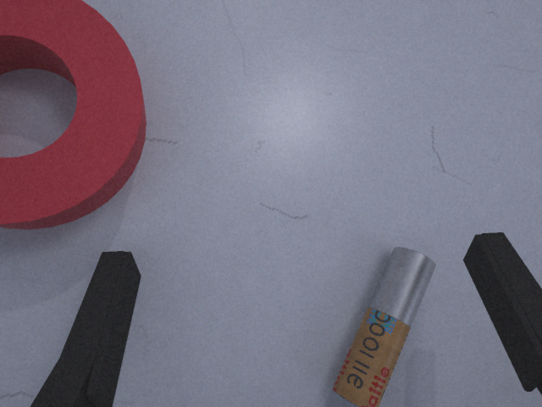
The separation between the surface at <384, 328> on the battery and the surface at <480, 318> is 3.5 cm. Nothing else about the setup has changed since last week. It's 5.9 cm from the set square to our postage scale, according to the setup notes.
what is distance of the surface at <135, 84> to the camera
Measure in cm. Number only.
8.2

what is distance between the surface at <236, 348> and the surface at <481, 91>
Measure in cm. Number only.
9.8

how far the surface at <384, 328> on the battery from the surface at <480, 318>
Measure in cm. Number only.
3.5

